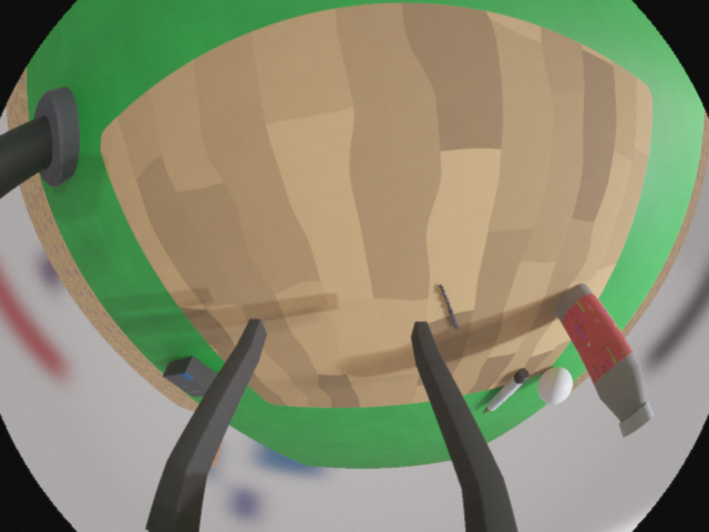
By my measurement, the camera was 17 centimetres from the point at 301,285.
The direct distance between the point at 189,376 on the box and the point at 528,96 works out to 42 centimetres.
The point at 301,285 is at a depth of 17 centimetres.
